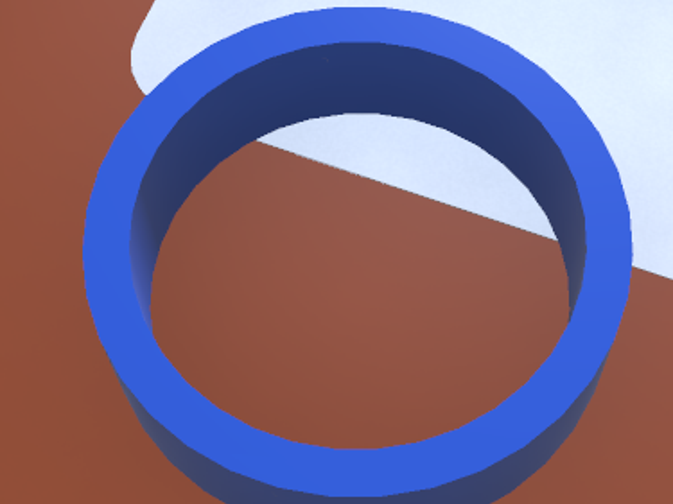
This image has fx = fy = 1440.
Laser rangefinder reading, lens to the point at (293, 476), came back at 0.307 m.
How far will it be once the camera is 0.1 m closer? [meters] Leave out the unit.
0.207
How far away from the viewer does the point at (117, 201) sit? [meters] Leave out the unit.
0.338
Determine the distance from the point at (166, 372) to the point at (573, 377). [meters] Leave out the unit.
0.09
